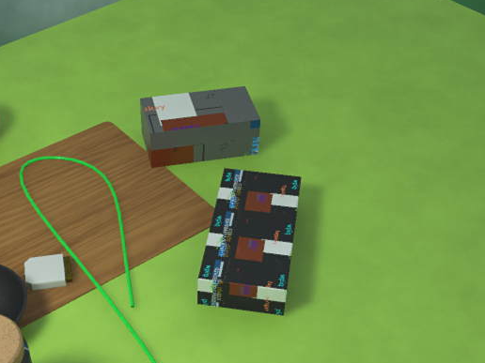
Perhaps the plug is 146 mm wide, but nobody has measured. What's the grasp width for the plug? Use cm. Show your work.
Distance ≈ 83.5 cm
Edge pixels: (25, 274), (70, 269)
Size in the image = √((70 - 25)² + (274 - 269)²) = 45 px
Focal length ≈ 790 px
Physical size = distance × size in the image / focal length = 83.5 × 45 / 790 = 4.8 cm
